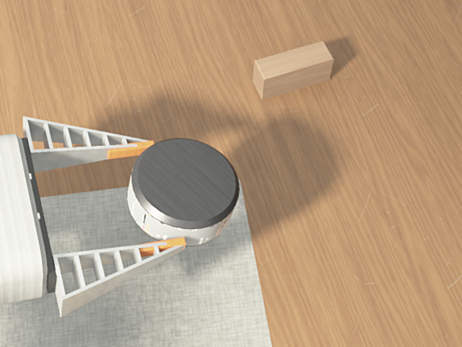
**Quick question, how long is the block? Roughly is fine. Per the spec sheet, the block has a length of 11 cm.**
11 cm

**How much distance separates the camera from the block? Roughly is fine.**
101 cm

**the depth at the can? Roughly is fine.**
78 cm

